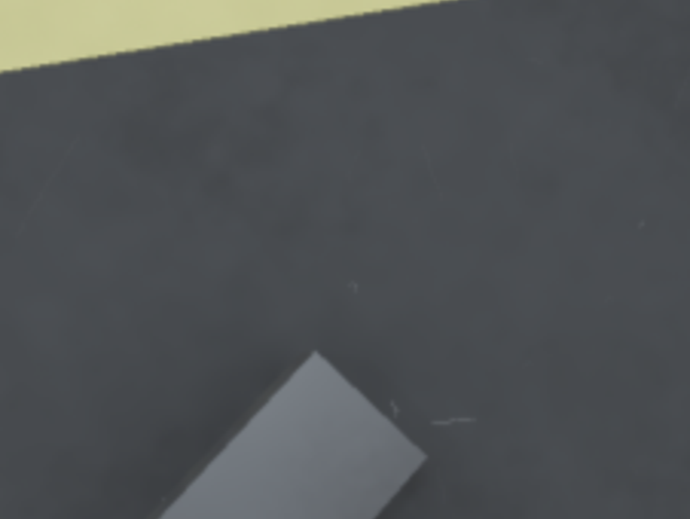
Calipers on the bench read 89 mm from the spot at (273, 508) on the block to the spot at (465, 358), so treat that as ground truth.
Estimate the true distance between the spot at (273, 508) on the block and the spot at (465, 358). 89 mm
